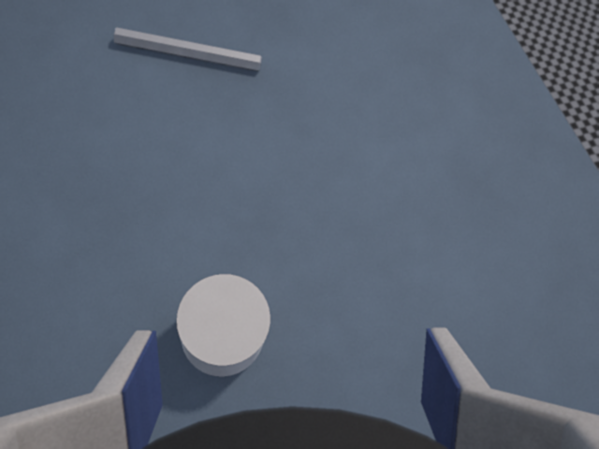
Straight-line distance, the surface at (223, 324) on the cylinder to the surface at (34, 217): 10.1 centimeters.
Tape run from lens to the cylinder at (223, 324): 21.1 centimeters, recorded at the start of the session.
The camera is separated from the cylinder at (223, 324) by 21.1 centimeters.
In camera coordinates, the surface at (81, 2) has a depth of 30.4 centimeters.
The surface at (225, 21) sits 31.5 centimeters from the camera.
